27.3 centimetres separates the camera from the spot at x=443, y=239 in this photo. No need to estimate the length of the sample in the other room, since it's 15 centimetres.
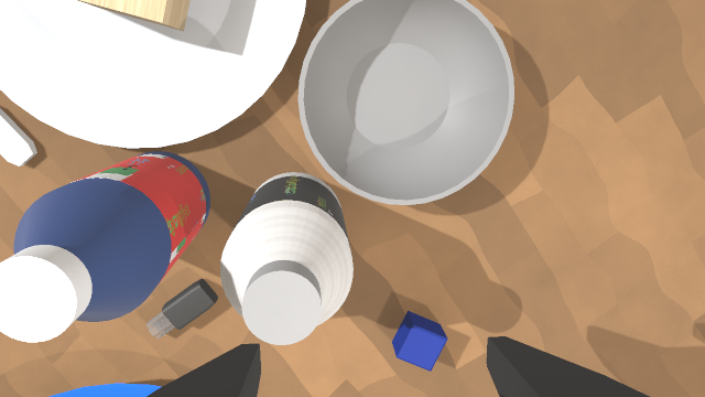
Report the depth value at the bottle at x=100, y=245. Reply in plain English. It's 15.8 centimetres away.
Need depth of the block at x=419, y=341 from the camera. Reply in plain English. That's 26.3 centimetres.
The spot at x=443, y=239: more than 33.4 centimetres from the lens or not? No
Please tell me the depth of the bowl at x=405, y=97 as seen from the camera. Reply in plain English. The depth is 25.5 centimetres.
